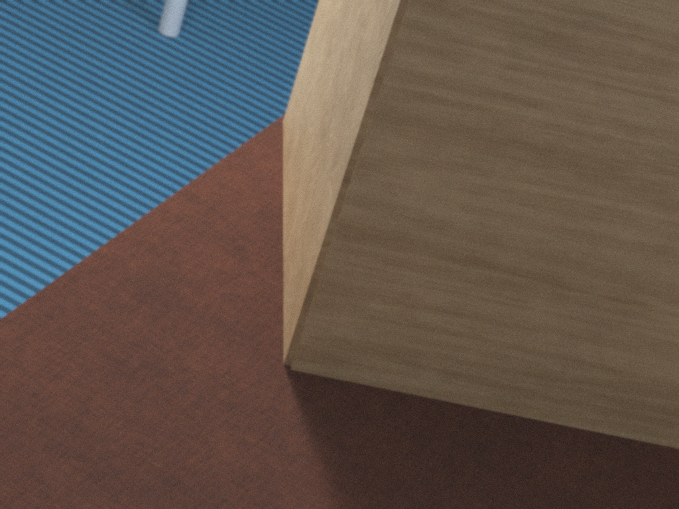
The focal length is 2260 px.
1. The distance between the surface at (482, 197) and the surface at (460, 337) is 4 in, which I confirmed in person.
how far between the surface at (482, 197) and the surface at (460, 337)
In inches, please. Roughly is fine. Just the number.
4
